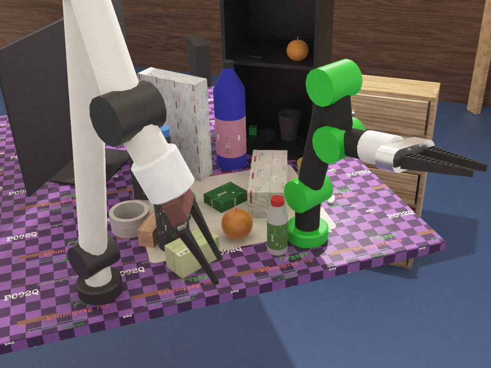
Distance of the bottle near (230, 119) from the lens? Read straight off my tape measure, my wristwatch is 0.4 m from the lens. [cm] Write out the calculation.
True span ≈ 31.6 cm
Edges: (227, 59), (233, 169)
Apparent span = sqrt((233 - 227)^2 + (169 - 59)^2) = 110 px
Focal length ≈ 600 px
Distance from the camera = focal length * true span / apparent span = 600 * 31.6 / 110 = 172.4 cm
